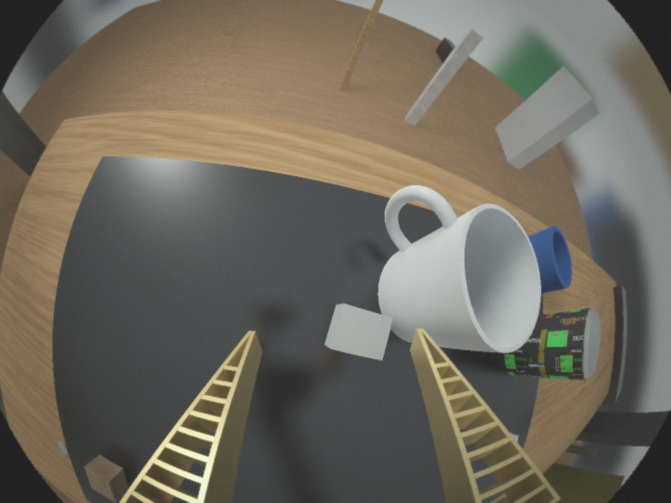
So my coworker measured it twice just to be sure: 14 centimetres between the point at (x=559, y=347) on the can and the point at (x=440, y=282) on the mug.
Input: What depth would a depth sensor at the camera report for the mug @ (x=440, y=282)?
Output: 8.7 centimetres.
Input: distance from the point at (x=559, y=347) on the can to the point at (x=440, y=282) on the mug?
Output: 14 centimetres.
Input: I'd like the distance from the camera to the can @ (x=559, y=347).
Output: 10.4 centimetres.
